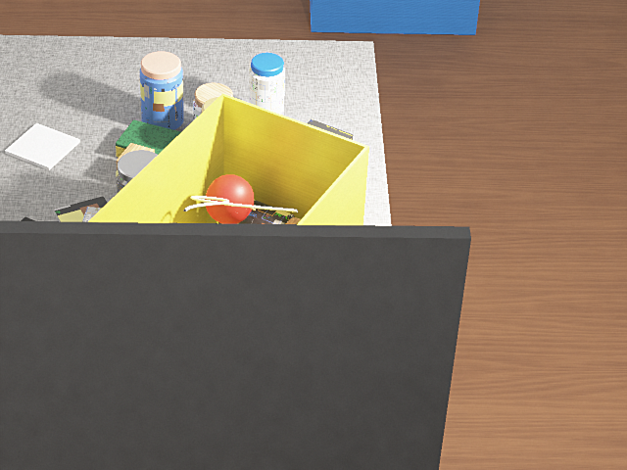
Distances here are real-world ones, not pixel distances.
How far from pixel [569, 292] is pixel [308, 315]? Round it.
1.8 meters.
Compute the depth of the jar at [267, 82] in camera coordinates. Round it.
2.6 meters.
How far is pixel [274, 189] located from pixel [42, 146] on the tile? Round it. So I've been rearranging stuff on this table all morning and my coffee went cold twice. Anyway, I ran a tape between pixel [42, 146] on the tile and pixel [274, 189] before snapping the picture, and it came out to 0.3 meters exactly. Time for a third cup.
0.3 meters.
